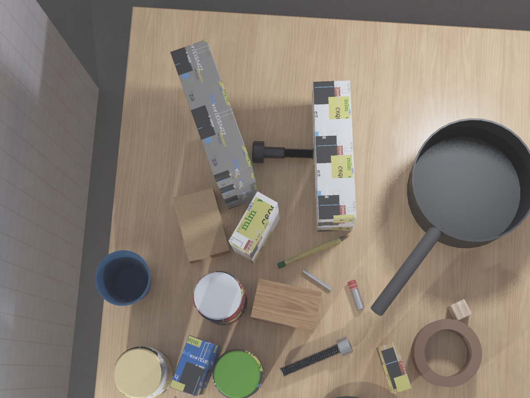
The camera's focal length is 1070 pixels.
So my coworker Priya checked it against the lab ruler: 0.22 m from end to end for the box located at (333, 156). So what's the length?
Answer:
0.22 m end to end.
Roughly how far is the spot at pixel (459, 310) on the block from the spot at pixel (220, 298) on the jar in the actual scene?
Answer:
I get 0.36 m.
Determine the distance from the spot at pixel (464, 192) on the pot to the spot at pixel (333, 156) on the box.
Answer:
0.24 m
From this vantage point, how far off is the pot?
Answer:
1.62 m.
